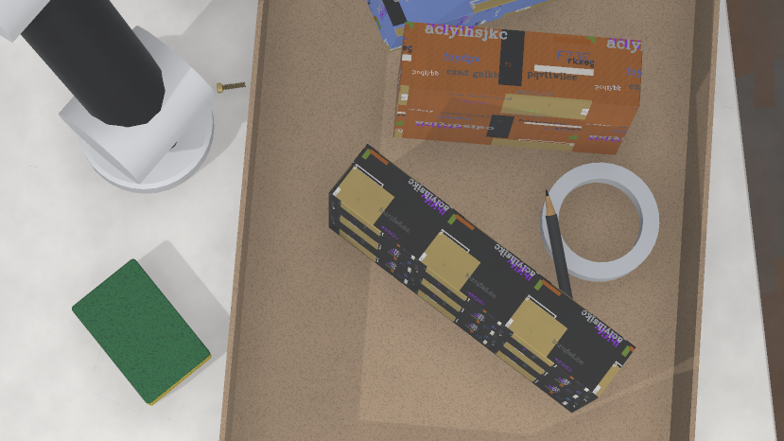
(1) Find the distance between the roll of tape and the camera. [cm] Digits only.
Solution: 210
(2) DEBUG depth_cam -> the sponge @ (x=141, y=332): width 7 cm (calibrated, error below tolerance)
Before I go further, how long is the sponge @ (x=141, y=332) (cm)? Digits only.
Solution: 11
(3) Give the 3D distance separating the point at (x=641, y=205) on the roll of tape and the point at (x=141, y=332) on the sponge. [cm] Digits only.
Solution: 45
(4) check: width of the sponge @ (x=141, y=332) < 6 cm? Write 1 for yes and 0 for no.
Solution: 0
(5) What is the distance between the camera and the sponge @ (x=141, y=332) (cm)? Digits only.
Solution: 203
